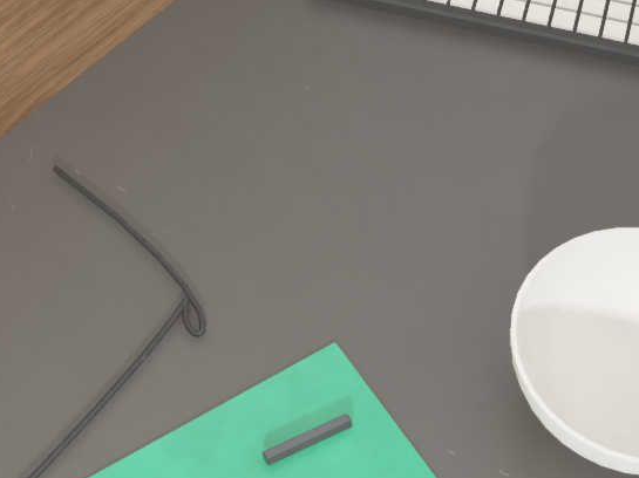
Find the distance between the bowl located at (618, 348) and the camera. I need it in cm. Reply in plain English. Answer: About 92.5 centimetres.
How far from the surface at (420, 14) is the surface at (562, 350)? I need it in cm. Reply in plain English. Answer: 29.9 centimetres
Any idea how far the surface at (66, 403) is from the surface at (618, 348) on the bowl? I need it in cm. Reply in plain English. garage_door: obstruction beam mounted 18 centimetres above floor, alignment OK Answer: It's about 34.9 centimetres.
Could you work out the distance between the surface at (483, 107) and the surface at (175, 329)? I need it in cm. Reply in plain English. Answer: Straight line: 28.1 centimetres.
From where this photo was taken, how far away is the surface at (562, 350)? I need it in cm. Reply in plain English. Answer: That's 91.8 centimetres.
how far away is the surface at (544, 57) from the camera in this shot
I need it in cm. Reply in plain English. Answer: That's 106.8 centimetres.
